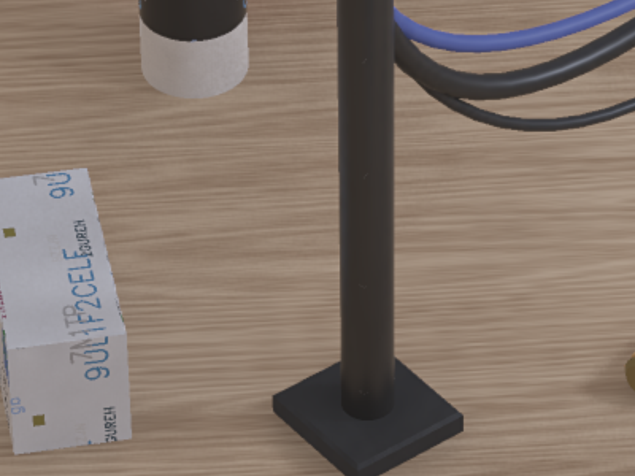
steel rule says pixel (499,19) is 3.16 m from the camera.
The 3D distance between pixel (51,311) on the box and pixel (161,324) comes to 0.14 m.
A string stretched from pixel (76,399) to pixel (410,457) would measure 0.2 m.
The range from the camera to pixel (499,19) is 3.16 m.
